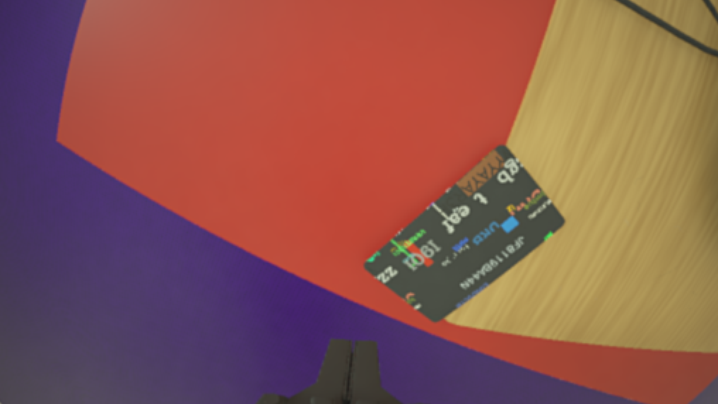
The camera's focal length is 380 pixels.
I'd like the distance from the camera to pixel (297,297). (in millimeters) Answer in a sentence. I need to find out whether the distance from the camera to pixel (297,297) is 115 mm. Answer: Its depth is about 1156 mm.
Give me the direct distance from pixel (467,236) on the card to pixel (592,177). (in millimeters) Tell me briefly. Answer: Estimated: 66 mm.
